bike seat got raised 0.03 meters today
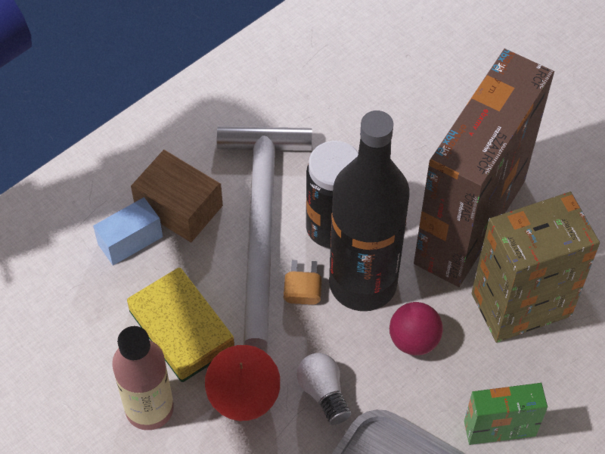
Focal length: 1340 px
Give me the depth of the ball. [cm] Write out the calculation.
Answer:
Real size ≈ 5.5 cm
Edges: (389, 328), (442, 328)
Size in the image = 442 − 389 = 53 px
Distance from the camera = focal length × real size / size in the image = 1340 × 5.5 / 53 = 139.1 cm
